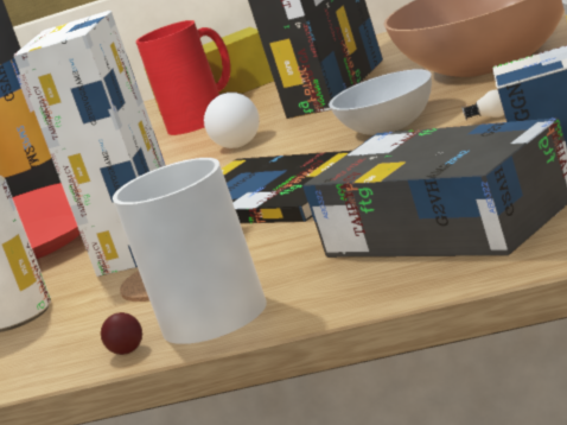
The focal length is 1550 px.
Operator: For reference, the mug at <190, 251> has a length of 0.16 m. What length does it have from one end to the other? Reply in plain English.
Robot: That's given as 0.16 m.
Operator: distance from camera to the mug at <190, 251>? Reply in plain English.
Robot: 1.273 m from the camera.
